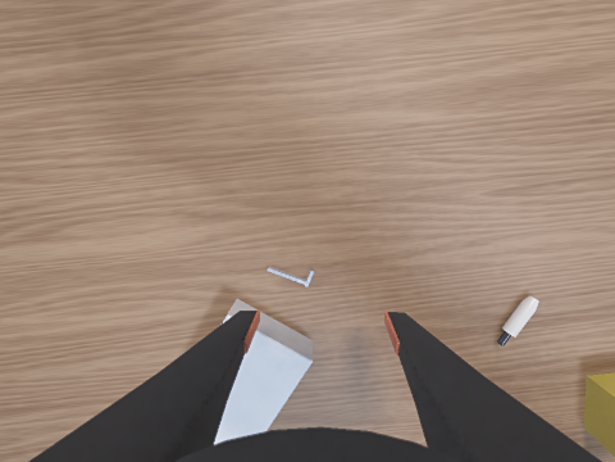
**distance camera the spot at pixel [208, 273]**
25 centimeters

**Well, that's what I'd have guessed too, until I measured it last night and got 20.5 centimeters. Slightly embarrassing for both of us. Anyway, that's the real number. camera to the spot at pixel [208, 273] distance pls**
20.5 centimeters

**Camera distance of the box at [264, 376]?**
19.1 centimeters

